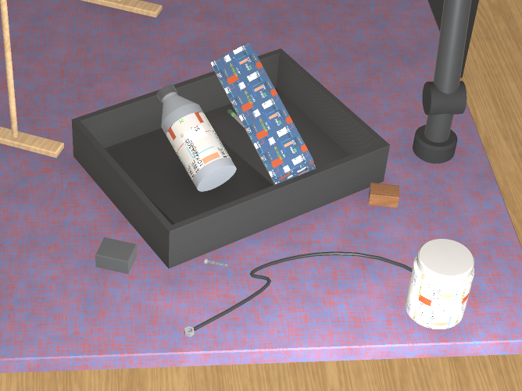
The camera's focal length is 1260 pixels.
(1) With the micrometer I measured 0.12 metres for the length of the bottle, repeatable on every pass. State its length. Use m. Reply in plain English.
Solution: You said it's 0.12 metres.
